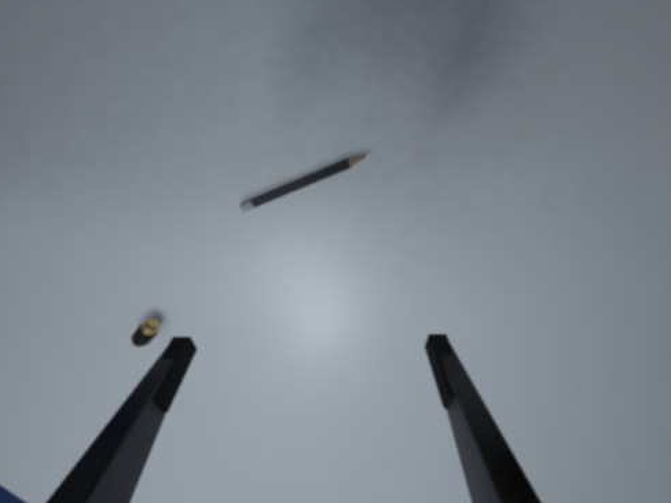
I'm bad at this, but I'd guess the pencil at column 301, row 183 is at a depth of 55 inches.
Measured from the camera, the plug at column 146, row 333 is 12 inches away.
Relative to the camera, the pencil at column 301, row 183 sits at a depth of 10 inches.
